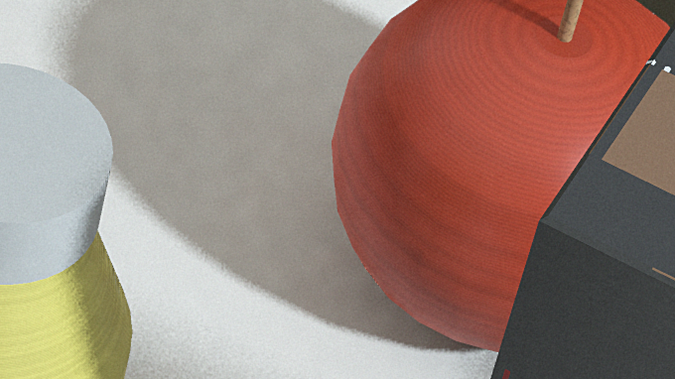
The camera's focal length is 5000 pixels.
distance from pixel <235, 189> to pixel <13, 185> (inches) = 7
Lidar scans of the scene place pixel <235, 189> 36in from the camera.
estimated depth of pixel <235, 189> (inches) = 36
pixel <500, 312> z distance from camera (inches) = 34.1
